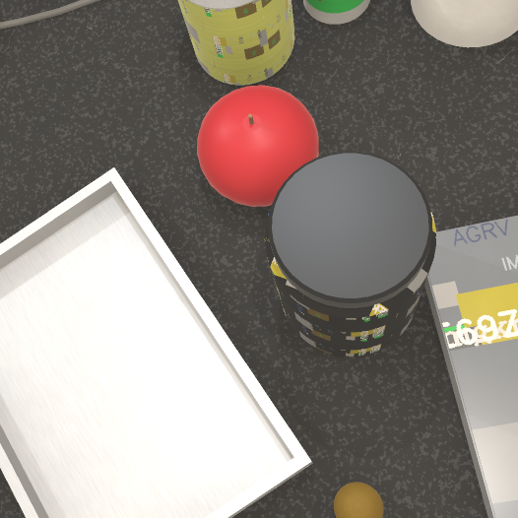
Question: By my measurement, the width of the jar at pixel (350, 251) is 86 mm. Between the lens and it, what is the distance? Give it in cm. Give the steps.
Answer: Physical size = 8.6 cm (from the question)
Edges: (266, 223), (425, 280)
Size in pixels = √((425 - 266)² + (280 - 223)²) = 169 px
Focal length ≈ 850 px
Distance = focal length × physical size / size in pixels = 850 × 8.6 / 169 = 43.3 cm
